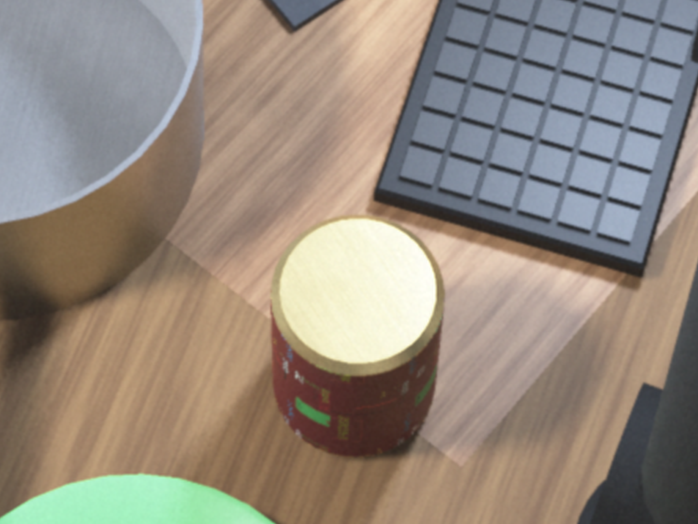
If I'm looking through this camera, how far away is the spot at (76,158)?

4.8 feet

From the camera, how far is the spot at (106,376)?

4.6 feet

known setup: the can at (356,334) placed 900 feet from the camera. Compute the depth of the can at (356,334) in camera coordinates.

It looks closer to 4.3 feet, so I'd double-check that 900 feet.

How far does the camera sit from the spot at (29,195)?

4.7 feet

